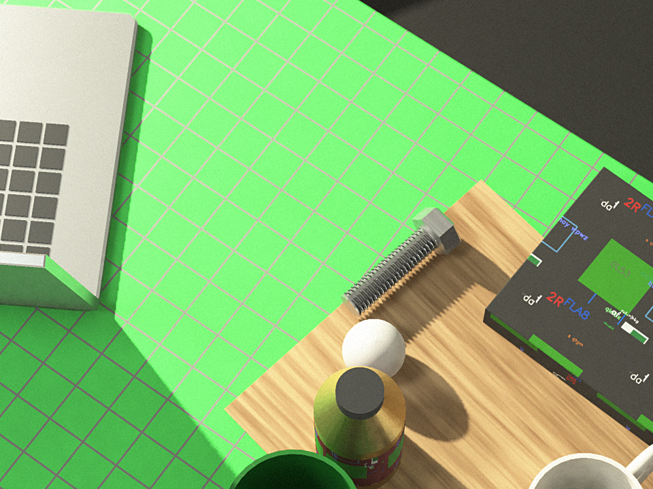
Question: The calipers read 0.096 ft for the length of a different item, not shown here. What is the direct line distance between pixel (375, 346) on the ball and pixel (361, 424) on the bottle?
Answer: 0.3 ft.

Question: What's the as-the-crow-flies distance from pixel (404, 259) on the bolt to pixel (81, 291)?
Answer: 0.7 ft.

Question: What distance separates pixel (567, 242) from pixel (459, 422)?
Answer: 0.5 ft.

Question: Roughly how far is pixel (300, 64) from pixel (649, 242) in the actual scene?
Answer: 0.9 ft.

